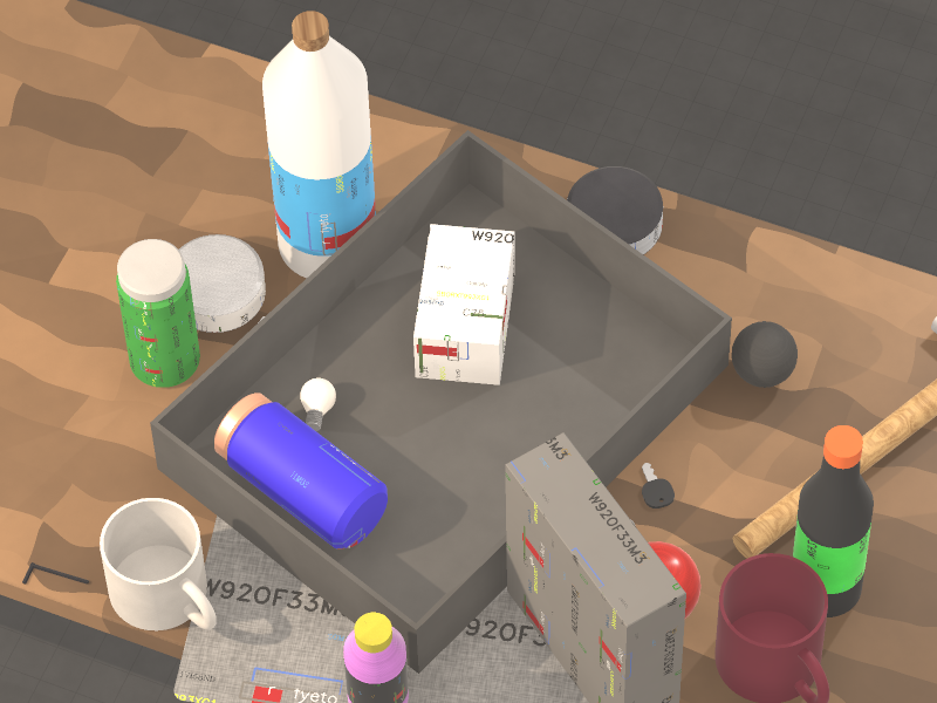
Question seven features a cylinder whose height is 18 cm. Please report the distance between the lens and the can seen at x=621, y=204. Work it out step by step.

True size ≈ 8.5 cm
Opposite edges: (586, 173), (661, 227)
Apparent size = √((661 - 586)² + (227 - 173)²) = 92 px
Focal length ≈ 3890 px
Distance = focal length × true size / apparent size = 3890 × 8.5 / 92 = 359.4 cm
